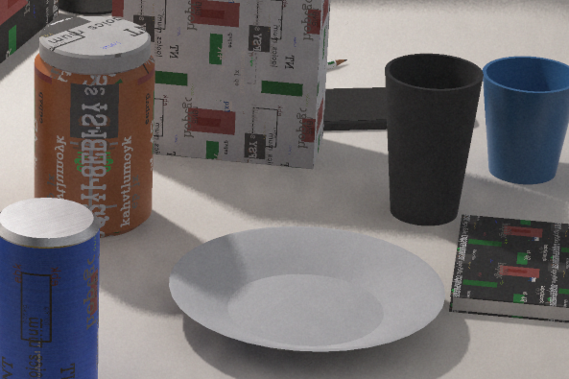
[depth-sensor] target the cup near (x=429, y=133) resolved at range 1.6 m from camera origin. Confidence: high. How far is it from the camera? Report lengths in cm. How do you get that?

Depth ≈ 160.0 cm, as given
Answer: 160.0 cm
